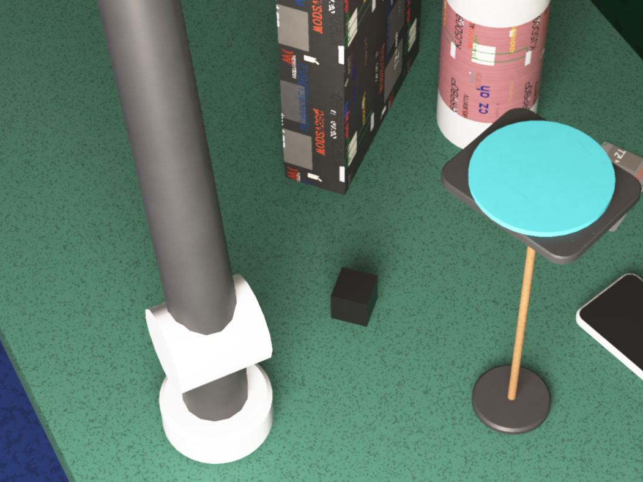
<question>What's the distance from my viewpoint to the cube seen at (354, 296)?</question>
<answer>about 136.6 cm</answer>
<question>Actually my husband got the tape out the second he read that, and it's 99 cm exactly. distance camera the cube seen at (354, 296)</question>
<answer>99 cm</answer>
